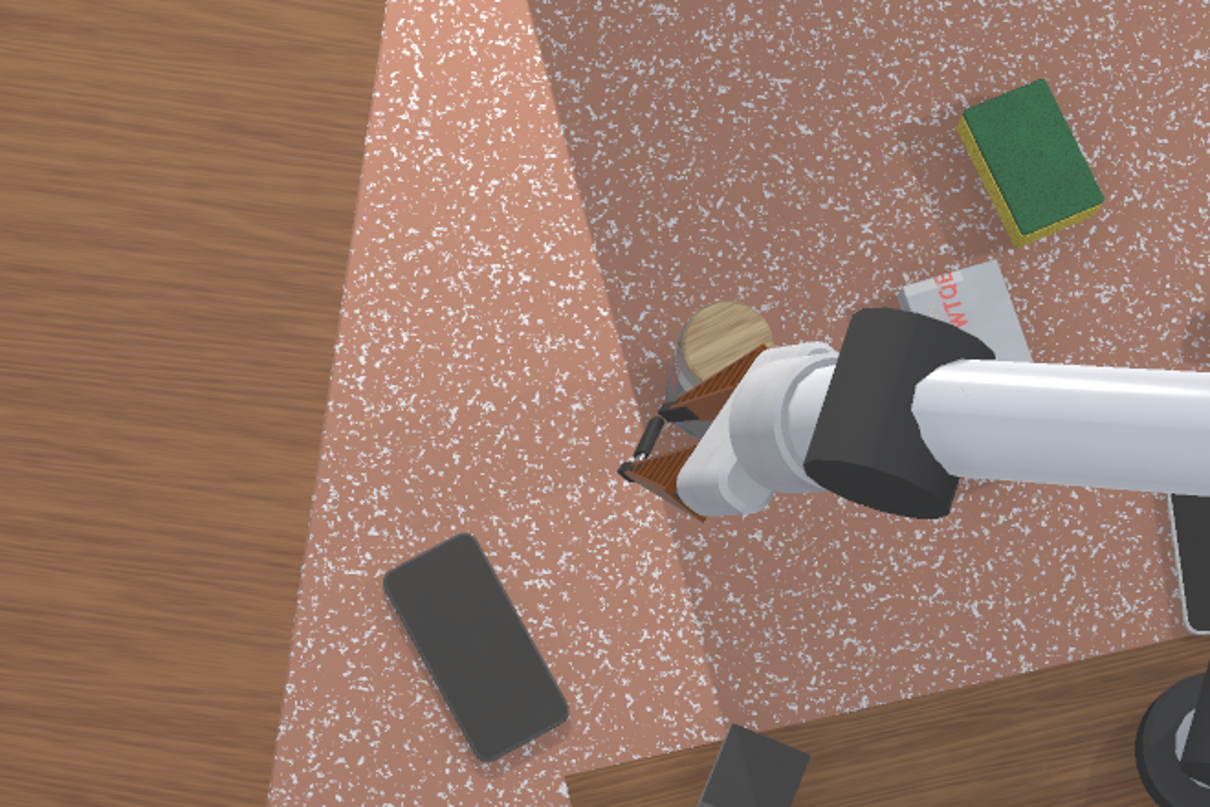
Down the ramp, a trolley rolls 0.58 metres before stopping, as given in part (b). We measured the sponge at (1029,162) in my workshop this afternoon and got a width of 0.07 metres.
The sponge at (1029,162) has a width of 0.07 metres.
